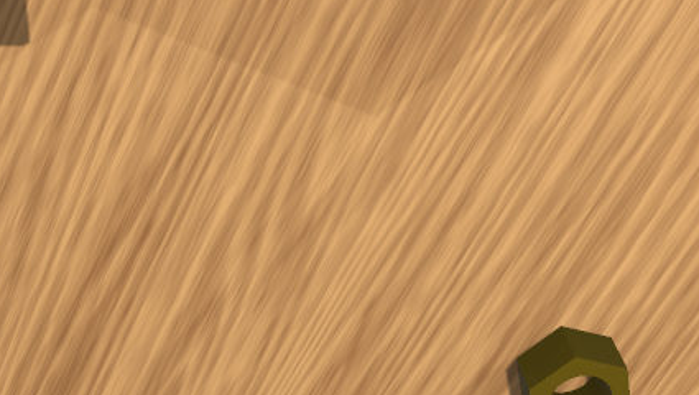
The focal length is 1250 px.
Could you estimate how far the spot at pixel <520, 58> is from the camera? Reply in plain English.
The camera is 44.2 cm from the spot at pixel <520, 58>.

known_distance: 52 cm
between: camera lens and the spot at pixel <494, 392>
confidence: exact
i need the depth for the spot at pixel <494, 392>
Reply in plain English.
52 cm from the camera.

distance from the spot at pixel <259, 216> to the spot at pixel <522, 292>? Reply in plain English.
Straight line: 11 cm.

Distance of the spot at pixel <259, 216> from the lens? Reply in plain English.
46.2 cm.

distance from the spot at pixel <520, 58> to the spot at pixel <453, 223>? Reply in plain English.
It comes to 6.9 cm.

